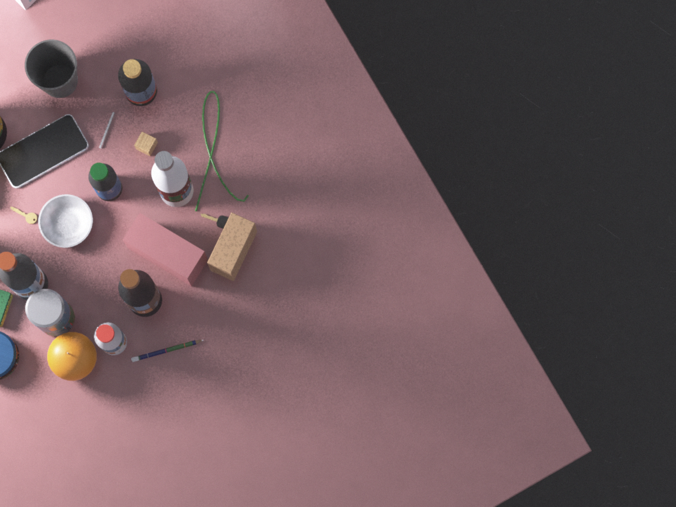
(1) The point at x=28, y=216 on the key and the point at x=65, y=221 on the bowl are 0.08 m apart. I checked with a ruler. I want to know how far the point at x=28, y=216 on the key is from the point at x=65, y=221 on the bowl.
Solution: 0.08 m
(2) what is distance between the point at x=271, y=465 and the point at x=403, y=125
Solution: about 1.31 m
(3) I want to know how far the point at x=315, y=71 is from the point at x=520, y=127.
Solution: about 1.01 m
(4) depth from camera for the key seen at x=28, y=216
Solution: about 3.52 m
